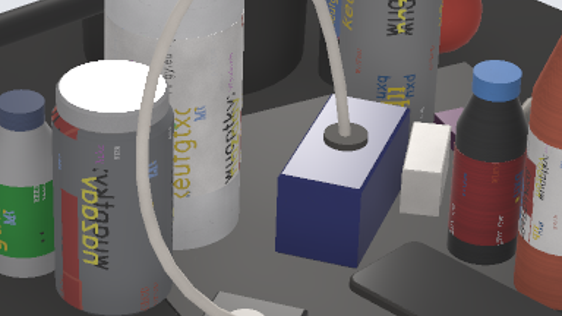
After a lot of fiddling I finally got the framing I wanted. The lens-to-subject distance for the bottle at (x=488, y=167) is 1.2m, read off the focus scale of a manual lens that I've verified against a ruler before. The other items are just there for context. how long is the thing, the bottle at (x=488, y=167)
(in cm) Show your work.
Depth ≈ 120.0 cm (as stated)
Opposite edges: (479, 264), (498, 60)
Size in the image = √((498 - 479)² + (264 - 60)²) = 205 px
Focal length ≈ 2400 px
Real size = depth · size in the image / focal length = 120.0 · 205 / 2400 = 10.2 cm
